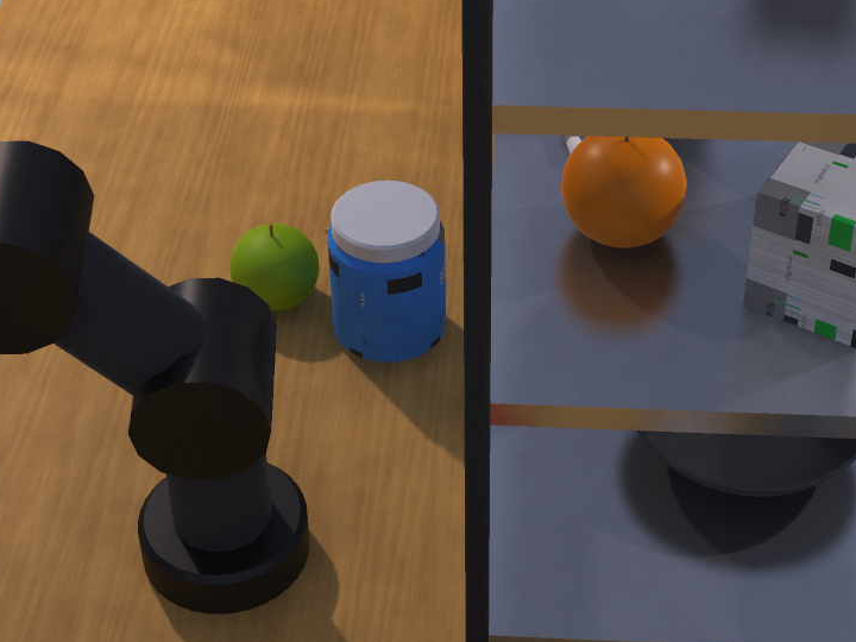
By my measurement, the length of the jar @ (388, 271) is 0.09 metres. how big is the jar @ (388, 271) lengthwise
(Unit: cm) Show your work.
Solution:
Physical span: about 9.0 cm (given)
So the length is 9.0 cm.
